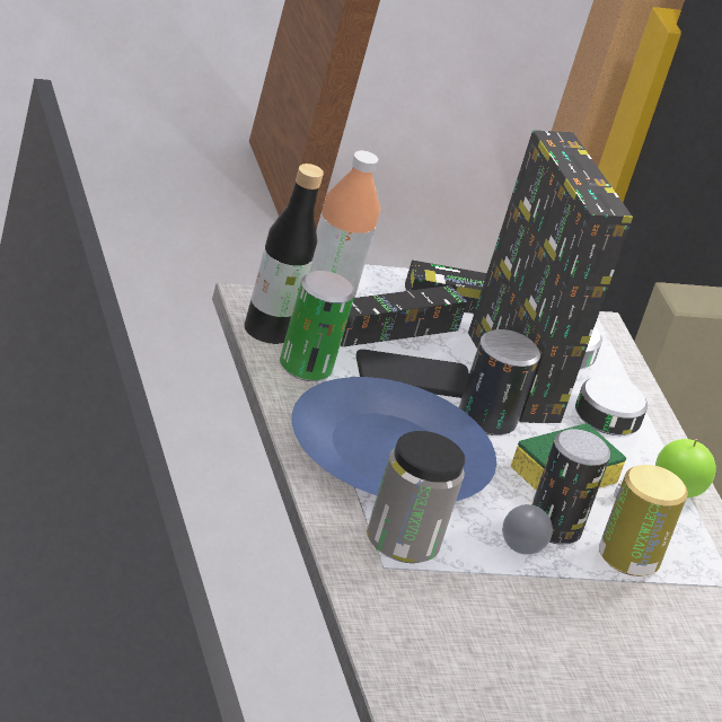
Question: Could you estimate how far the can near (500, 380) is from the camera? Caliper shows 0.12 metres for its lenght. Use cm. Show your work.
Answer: Real size = 12.0 cm, as given
Edge pixels: (483, 429), (515, 332)
Apparent size = sqrt((515 - 483)**2 + (429 - 332)**2) = 102 px
Focal length ~ 2770 px
Distance from the camera = focal length * real size / apparent size = 2770 * 12.0 / 102 = 325.9 cm
